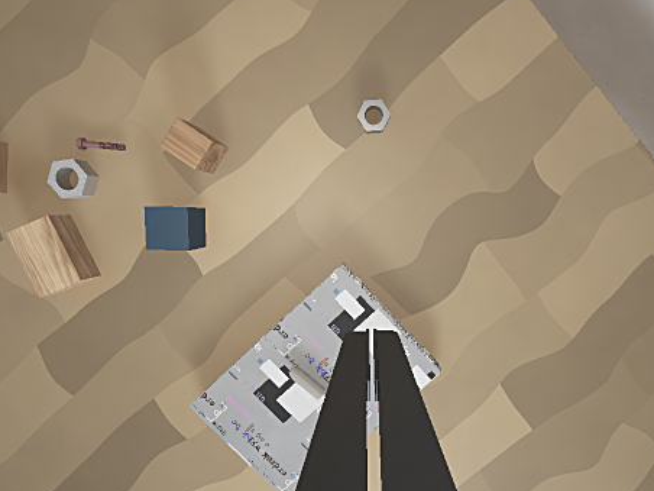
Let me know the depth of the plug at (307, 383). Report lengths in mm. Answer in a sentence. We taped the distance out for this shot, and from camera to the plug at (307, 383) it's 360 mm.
That's 360 mm.

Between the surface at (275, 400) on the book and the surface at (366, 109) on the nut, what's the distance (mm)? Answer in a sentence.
I get 275 mm.

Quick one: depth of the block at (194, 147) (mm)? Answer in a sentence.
The depth is 345 mm.

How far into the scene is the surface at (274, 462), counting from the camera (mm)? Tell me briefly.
383 mm from the camera.

